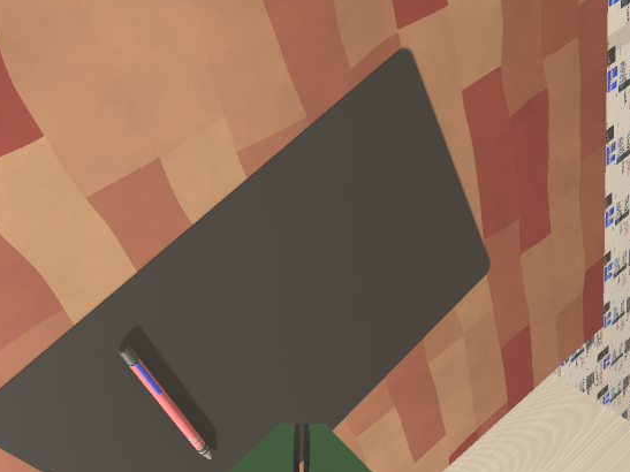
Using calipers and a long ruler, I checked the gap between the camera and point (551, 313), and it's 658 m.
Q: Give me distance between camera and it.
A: I think there's been a mix-up: it looks like 658 mm, not 658 m.
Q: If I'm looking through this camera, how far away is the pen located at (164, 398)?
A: Around 389 mm
